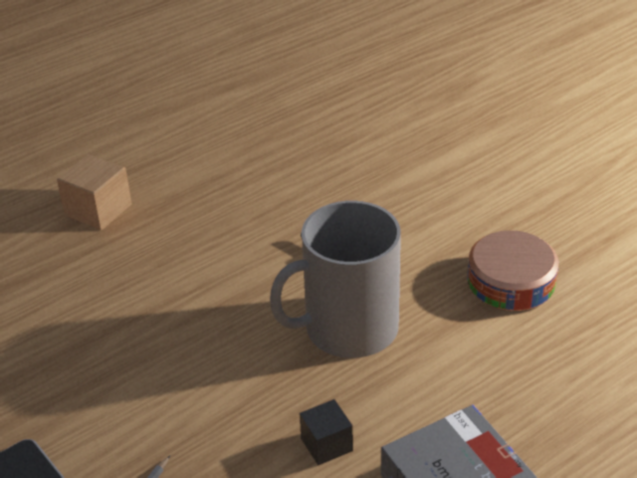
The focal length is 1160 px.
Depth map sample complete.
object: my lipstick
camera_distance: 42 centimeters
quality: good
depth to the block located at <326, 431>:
95 centimeters
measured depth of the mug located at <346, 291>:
101 centimeters
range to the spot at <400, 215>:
122 centimeters
